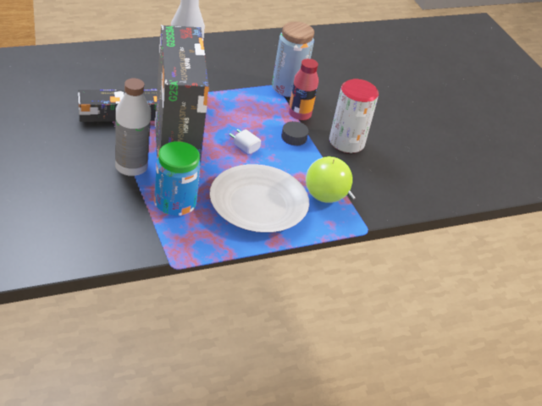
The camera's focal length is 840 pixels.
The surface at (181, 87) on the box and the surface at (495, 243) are 1.69 m apart.
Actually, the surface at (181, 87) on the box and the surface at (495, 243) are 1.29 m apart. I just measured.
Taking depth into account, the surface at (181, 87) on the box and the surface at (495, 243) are 1.29 m apart.
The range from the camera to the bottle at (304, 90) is 1.17 m.
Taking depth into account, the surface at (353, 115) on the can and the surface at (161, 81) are 0.26 m apart.
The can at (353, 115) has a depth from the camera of 1.12 m.
